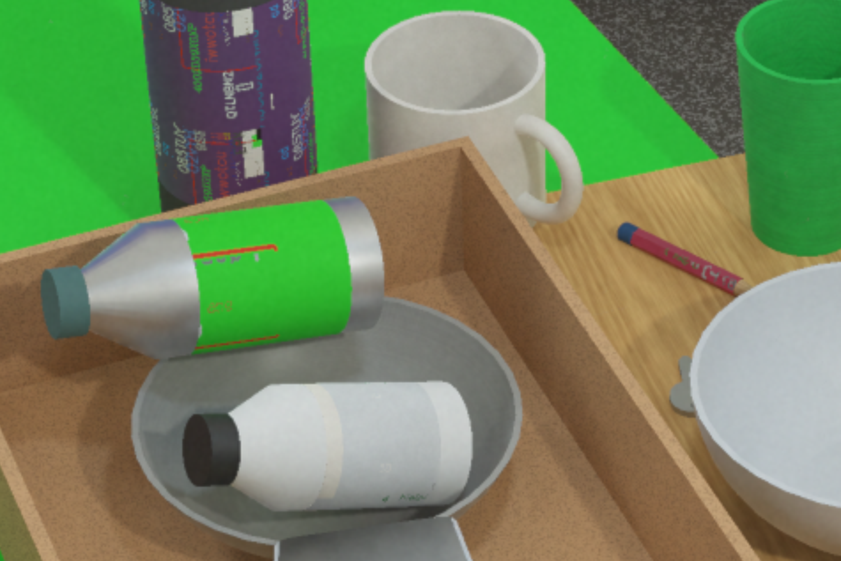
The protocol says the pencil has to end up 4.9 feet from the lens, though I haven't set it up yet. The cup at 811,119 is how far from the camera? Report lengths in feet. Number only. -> 4.9
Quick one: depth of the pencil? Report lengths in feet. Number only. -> 5
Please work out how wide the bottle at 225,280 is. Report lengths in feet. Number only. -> 0.2
